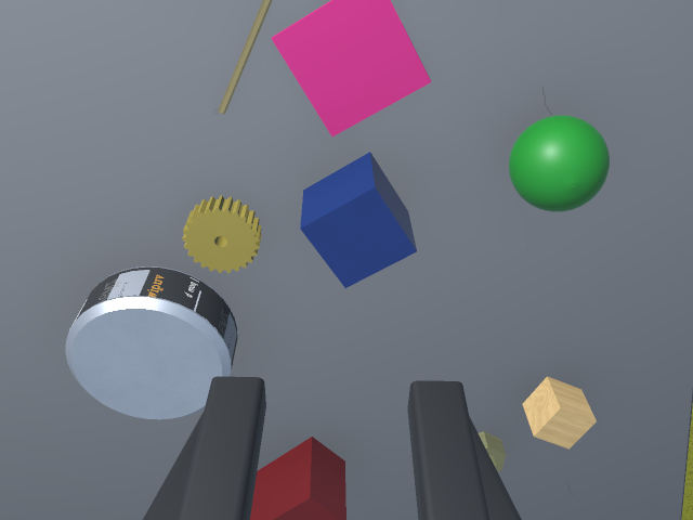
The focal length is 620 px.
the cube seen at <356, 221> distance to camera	27.4 centimetres.
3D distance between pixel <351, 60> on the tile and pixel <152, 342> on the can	16.9 centimetres.
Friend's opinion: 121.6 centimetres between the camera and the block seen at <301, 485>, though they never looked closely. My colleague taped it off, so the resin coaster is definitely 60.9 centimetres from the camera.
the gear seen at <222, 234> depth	30.5 centimetres.
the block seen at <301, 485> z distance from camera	37.7 centimetres.
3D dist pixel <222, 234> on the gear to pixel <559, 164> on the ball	15.9 centimetres.
